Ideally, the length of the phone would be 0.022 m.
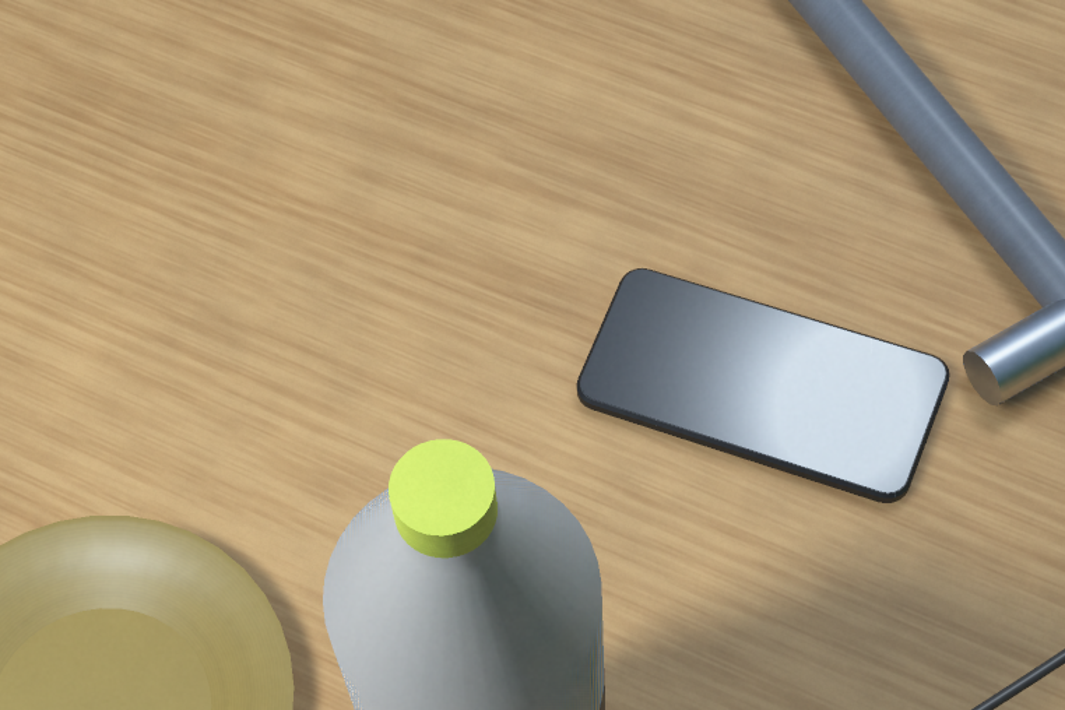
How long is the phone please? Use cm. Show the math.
Distance: about 93.8 cm
Endpoints: (599, 329), (928, 435)
Size in pixels = sqrt((928 - 599)^2 + (435 - 329)^2) = 346 px
Focal length: about 2150 px
Actual size = distance * size in pixels / focal length = 93.8 * 346 / 2150 = 15.1 cm
